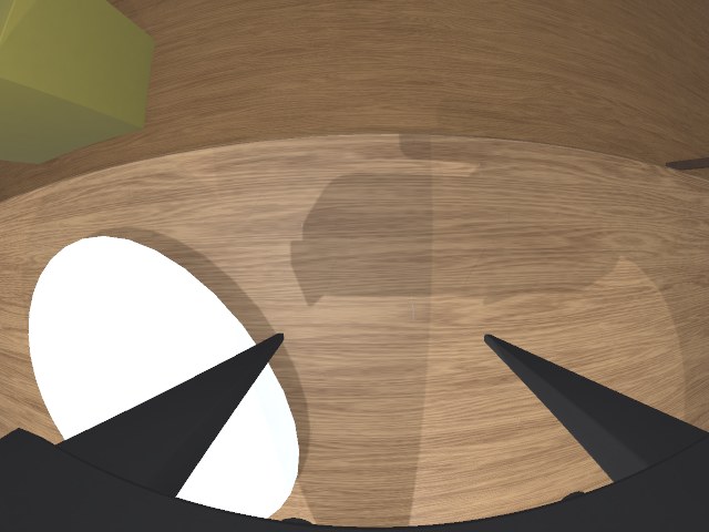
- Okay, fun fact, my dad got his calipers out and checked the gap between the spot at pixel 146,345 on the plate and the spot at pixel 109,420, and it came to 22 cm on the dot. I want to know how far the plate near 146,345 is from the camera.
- Around 25.9 cm.
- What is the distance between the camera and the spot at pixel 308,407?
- Around 27.1 cm.
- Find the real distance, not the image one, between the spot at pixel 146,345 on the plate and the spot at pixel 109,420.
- 22 cm.
